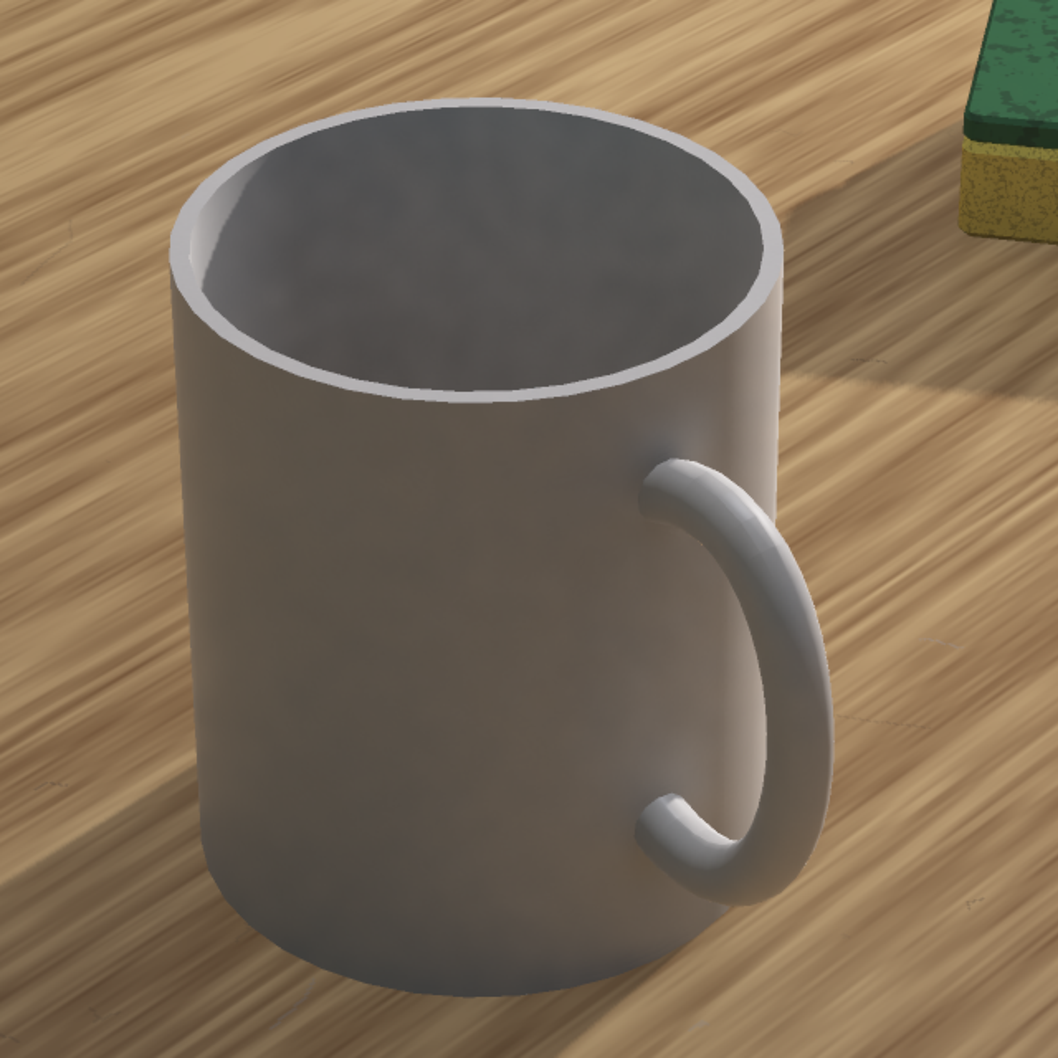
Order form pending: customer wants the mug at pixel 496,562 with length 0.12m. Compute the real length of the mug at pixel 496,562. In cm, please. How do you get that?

Distance from the camera ≈ 70.4 cm
Edge pixels: (479, 98), (529, 992)
Size in pixels = √((529 − 479)² + (992 − 98)²) = 895 px
Focal length ≈ 4520 px
Actual size = distance from the camera × size in pixels / focal length = 70.4 × 895 / 4520 = 13.9 cm
